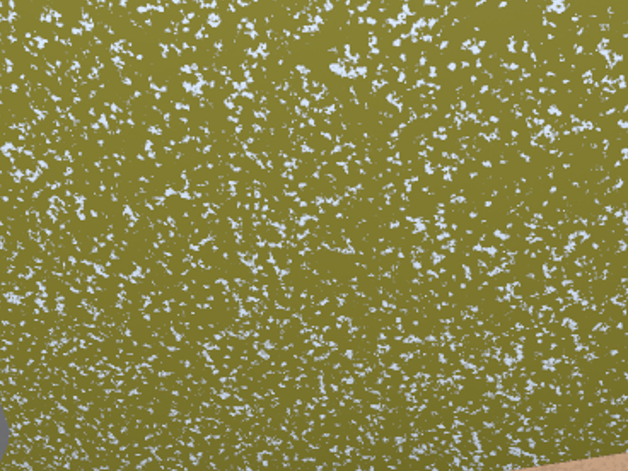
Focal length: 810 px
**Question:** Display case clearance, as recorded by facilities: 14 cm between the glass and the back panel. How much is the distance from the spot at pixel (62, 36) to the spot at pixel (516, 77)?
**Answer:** About 9.8 cm.

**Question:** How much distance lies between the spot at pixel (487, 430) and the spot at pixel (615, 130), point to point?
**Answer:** approx 9.9 cm

